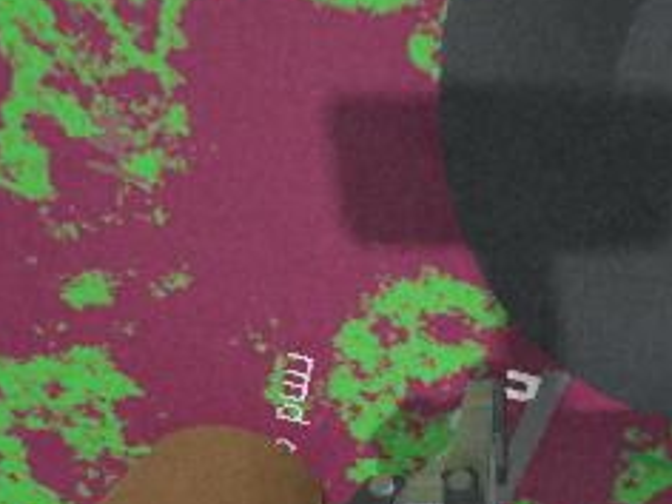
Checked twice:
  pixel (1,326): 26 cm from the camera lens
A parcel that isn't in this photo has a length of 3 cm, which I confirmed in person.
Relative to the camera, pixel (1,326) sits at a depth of 26 cm.
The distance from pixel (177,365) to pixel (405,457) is 9 cm.
